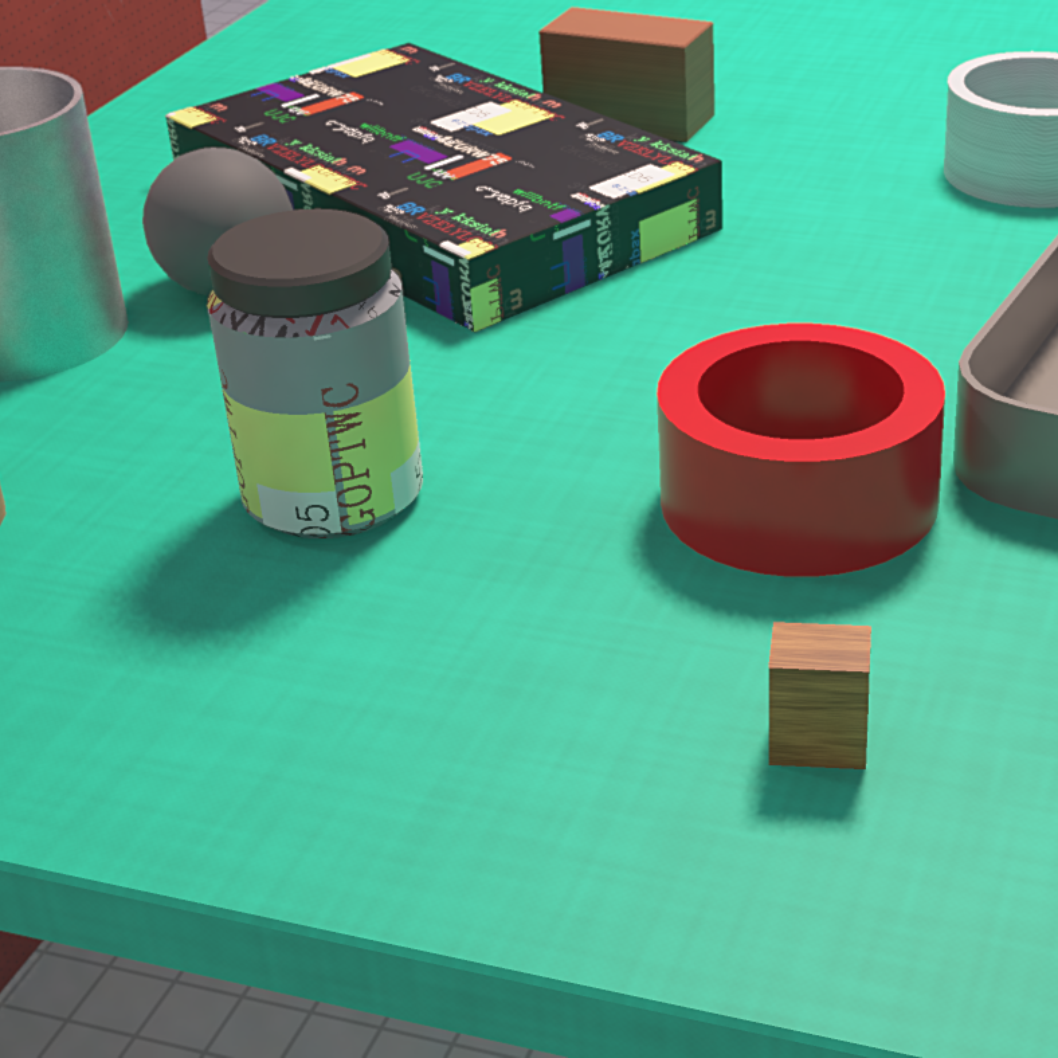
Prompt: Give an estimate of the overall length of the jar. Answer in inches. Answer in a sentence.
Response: The span of the jar along its longest direction is 4.7 inches.

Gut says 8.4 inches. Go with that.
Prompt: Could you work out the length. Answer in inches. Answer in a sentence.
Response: The longest visible dimension of the jar is 4.7 inches.

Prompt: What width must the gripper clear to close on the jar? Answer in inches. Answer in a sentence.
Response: For the jar, the width is 2.6 inches.

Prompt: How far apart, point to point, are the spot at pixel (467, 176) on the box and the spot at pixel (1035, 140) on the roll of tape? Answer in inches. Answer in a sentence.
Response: In the real scene, the spot at pixel (467, 176) on the box and the spot at pixel (1035, 140) on the roll of tape are separated by 10.9 inches, point to point.

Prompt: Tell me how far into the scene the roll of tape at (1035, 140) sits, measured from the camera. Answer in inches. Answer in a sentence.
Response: Relative to the camera, the roll of tape at (1035, 140) sits at a depth of 37.3 inches.

